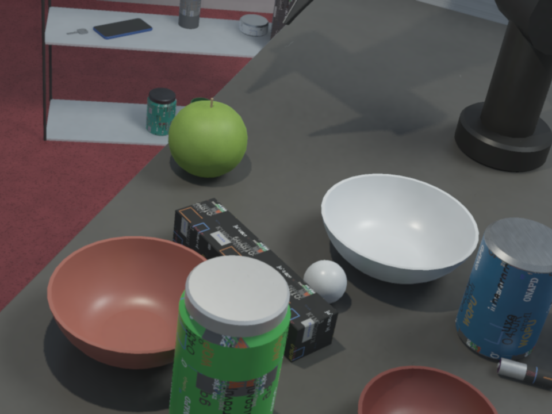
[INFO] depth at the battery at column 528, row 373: 79 centimetres
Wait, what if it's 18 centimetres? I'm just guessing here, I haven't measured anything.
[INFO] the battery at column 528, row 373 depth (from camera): 79 centimetres
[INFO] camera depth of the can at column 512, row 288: 76 centimetres
